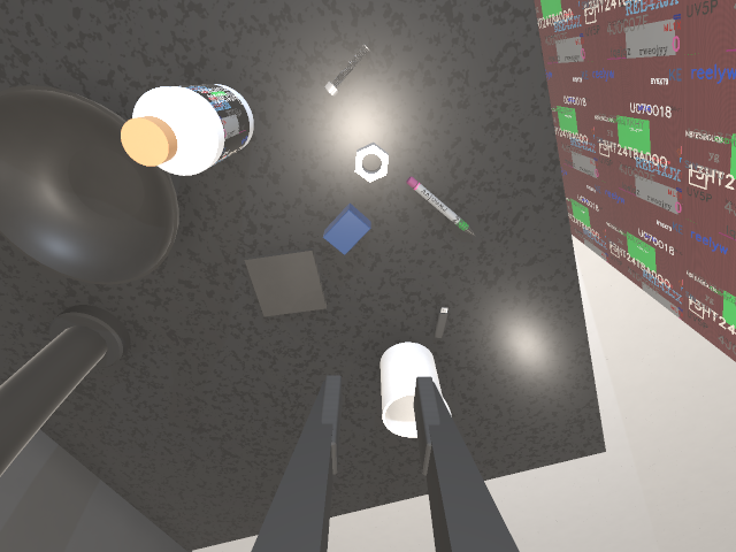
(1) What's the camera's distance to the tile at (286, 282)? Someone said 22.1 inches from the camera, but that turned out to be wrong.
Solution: 17.6 inches
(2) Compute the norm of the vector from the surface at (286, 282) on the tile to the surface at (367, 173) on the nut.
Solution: 6.5 inches
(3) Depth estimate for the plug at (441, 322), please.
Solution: 18.7 inches
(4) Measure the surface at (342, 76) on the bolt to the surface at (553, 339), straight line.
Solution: 16.3 inches
